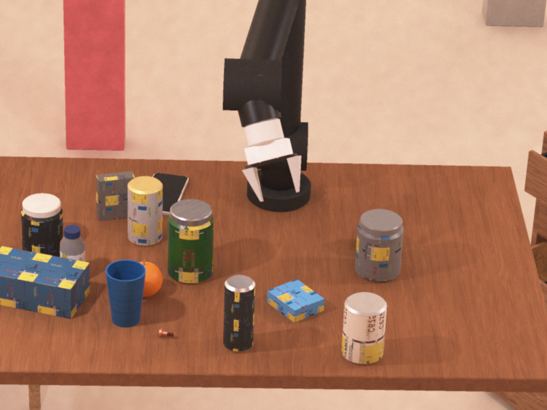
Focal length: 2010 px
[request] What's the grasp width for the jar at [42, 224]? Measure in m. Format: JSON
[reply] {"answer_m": 0.07}
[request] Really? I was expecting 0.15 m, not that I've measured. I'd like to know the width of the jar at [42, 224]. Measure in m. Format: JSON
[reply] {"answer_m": 0.07}
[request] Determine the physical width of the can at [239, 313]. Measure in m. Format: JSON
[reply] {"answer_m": 0.05}
